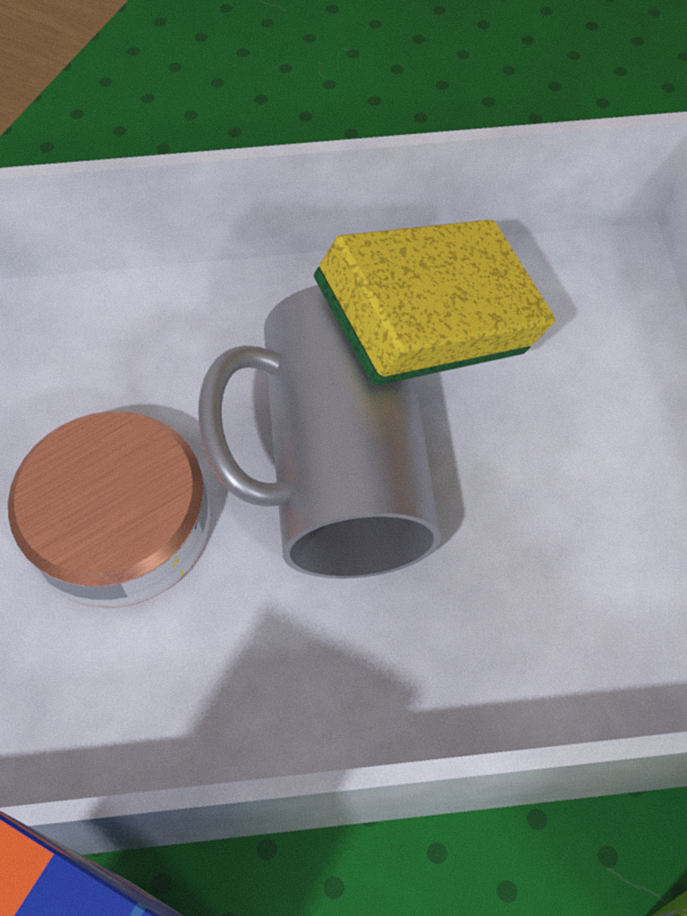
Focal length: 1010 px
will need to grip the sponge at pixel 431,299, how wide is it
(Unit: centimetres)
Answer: 6.4
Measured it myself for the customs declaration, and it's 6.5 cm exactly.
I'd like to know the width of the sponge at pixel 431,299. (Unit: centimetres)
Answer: 6.5
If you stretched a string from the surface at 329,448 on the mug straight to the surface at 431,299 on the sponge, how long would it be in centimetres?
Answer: 7.8
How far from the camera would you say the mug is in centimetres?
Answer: 41.5
